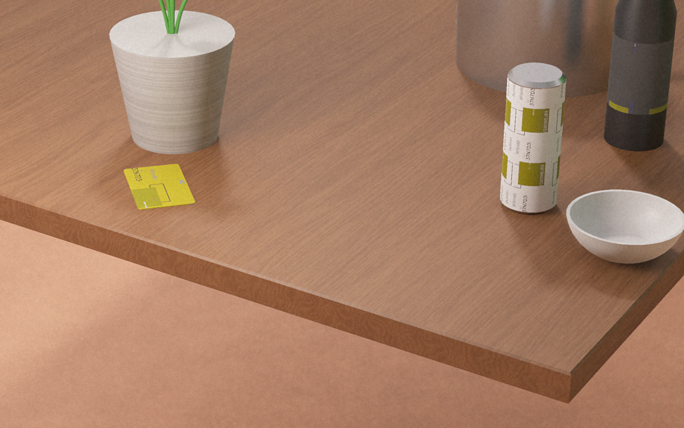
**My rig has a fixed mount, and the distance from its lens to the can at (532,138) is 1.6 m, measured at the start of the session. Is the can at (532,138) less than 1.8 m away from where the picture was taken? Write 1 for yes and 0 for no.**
1

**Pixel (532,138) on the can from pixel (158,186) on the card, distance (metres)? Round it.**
Between pixel (532,138) on the can and pixel (158,186) on the card, the distance is 0.3 m.

